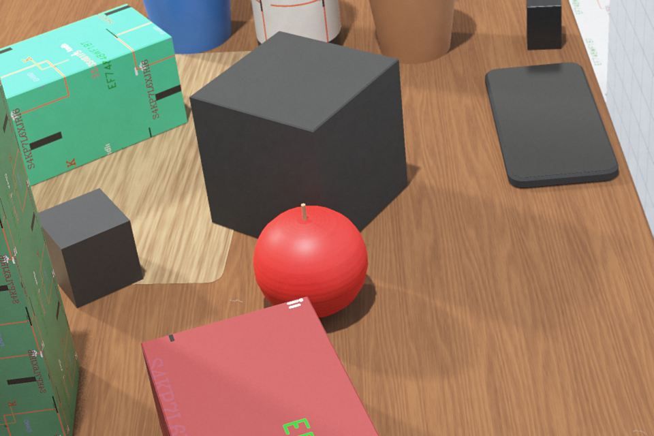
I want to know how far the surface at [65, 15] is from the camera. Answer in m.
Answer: 1.127 m
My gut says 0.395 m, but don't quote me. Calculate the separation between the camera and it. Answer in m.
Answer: 1.127 m
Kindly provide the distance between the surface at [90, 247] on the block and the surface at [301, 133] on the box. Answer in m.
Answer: 0.145 m
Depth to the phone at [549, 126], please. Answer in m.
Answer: 0.891 m
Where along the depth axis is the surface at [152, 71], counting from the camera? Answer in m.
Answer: 0.92 m
